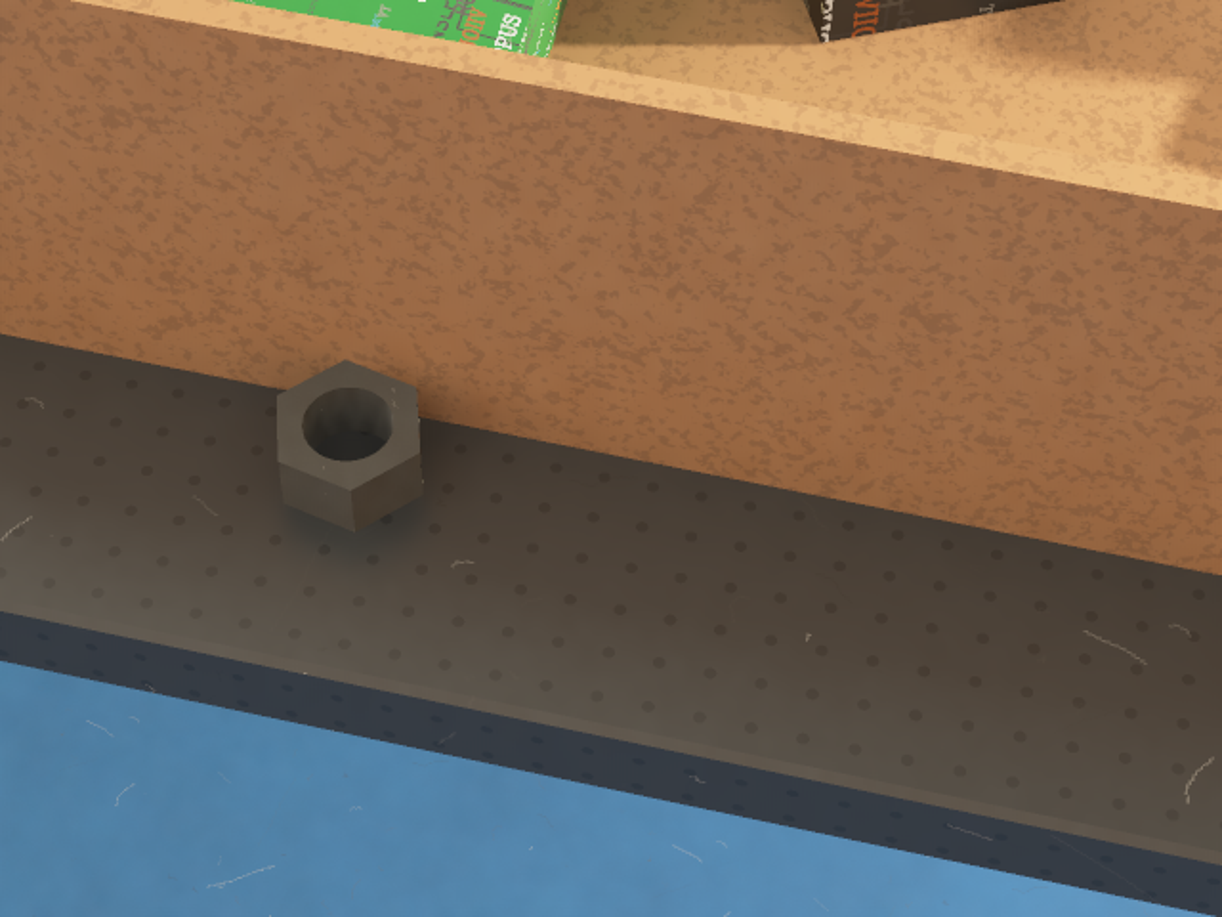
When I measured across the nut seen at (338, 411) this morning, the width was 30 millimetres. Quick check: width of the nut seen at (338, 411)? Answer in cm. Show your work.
Real size = 3.0 cm (your figure)
No estimate is needed, so the answer is 3.0 cm.
